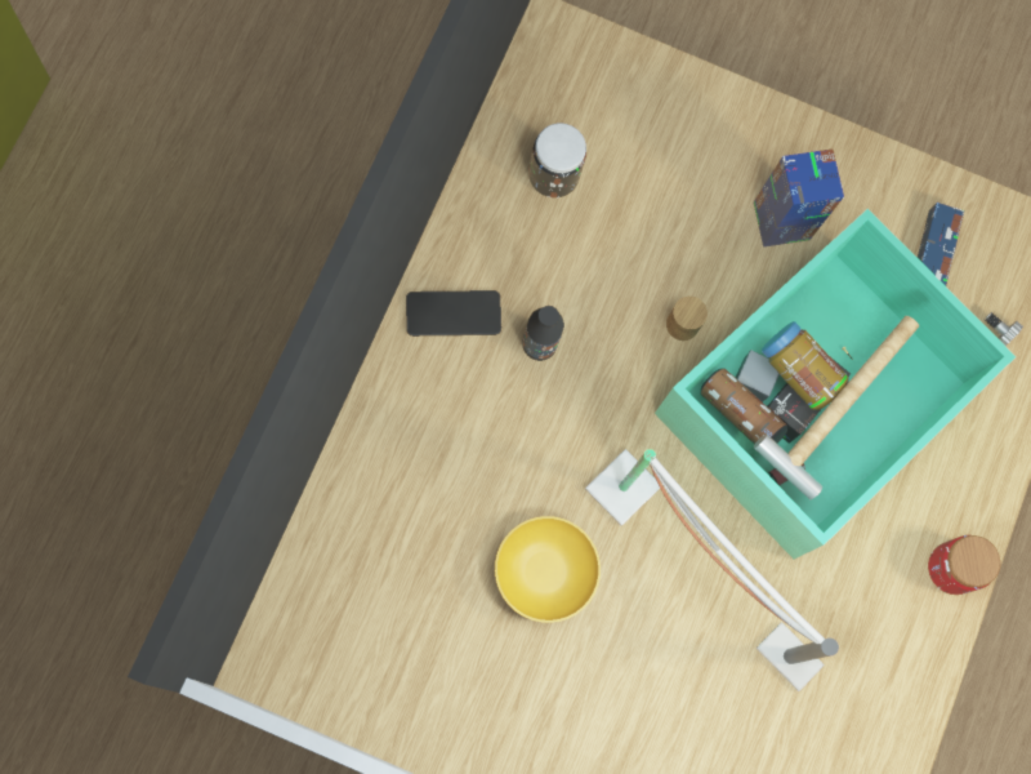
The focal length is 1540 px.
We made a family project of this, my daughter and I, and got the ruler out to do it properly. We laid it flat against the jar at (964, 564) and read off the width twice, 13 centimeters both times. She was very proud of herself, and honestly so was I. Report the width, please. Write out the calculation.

Physical span = 13.0 cm, as given
So the width is 13.0 cm.
